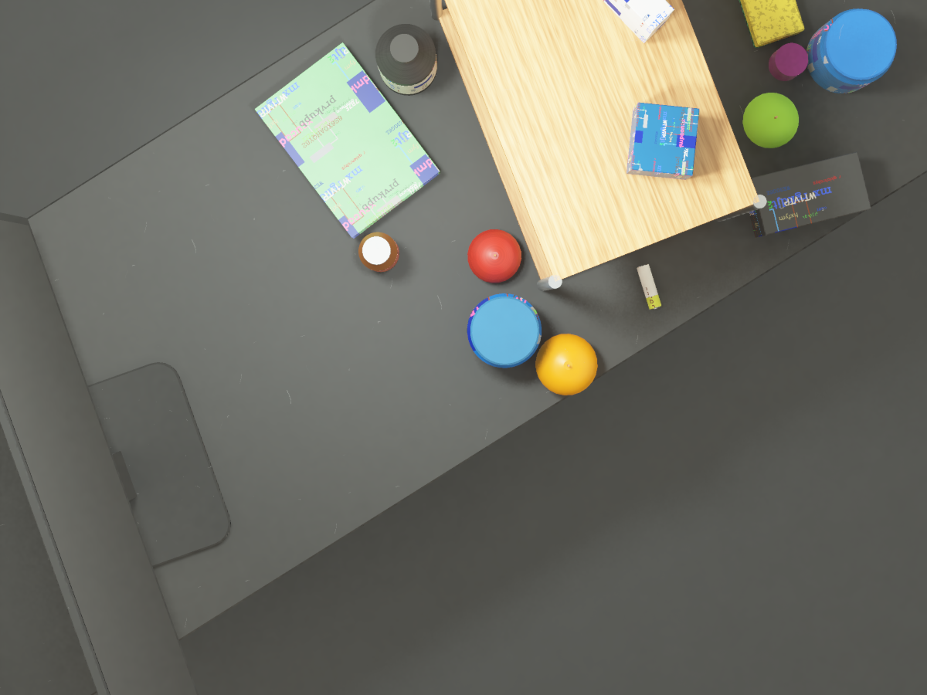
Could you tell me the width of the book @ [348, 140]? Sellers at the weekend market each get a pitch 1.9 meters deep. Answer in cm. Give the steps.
Depth ≈ 206.2 cm
Edges: (303, 174), (391, 108)
Apparent span = sqrt((391 - 303)^2 + (174 - 108)^2) = 110 px
Focal length ≈ 1840 px
Real span = depth * apparent span / focal length = 206.2 * 110 / 1840 = 12.3 cm
